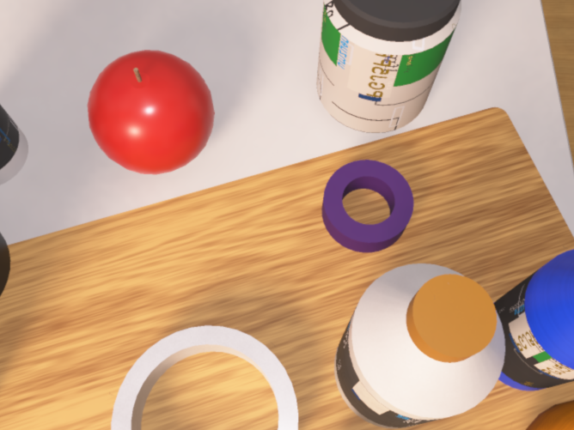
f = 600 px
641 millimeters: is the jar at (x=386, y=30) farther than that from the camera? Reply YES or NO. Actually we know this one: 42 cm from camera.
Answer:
NO
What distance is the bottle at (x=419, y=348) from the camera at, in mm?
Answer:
304 millimeters
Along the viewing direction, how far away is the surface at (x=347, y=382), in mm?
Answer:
408 millimeters
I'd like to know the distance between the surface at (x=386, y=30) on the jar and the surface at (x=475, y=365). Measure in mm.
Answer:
234 millimeters
